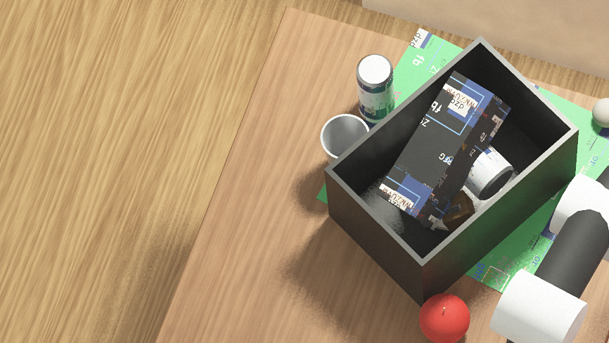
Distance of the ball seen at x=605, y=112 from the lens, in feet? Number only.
14.9
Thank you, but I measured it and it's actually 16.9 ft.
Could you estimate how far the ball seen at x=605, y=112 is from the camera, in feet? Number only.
16.9
